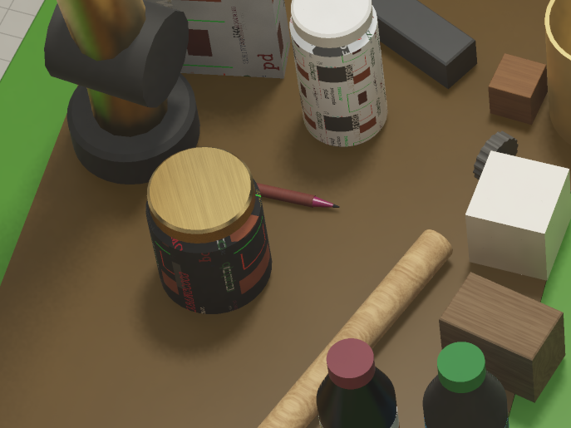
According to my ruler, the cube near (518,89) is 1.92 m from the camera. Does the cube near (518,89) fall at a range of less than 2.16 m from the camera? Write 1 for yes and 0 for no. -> 1
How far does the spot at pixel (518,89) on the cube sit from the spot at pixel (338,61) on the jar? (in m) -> I get 0.12 m.
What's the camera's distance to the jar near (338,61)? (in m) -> 1.87 m from the camera.
